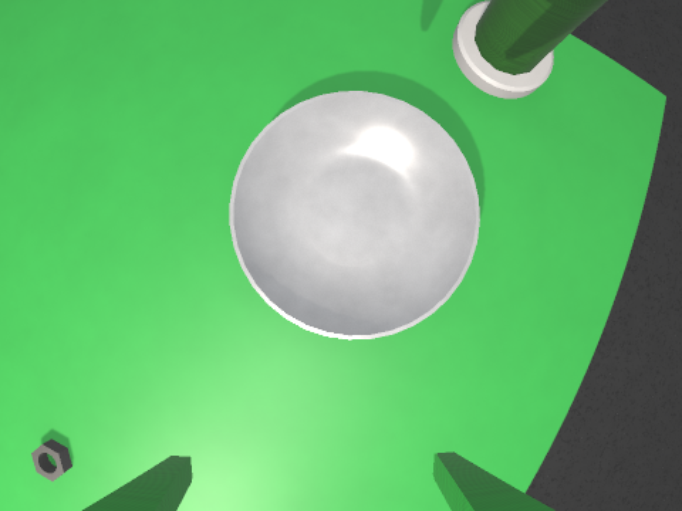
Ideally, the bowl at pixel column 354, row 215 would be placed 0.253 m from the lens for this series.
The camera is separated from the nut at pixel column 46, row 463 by 0.339 m.
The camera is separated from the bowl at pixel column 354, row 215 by 0.36 m.
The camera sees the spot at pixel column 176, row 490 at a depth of 0.083 m.
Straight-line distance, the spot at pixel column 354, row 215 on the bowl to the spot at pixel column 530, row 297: 0.161 m.
